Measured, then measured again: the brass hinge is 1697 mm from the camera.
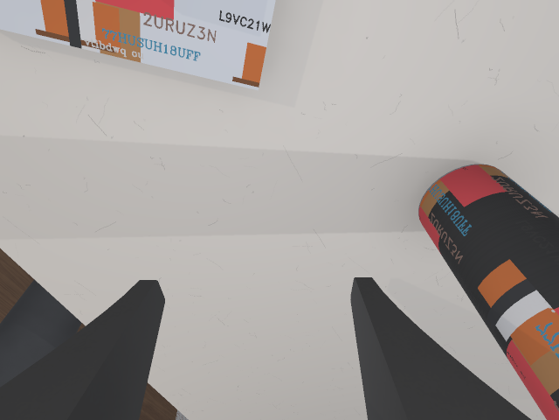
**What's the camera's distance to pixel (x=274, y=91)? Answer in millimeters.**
Its depth is about 152 mm.

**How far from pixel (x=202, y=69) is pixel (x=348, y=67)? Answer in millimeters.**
Roughly 68 mm in a straight line.

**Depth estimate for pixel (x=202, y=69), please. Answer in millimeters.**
Depth: 134 mm.

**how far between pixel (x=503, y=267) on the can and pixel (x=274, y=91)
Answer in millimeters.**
Looks like 128 mm.

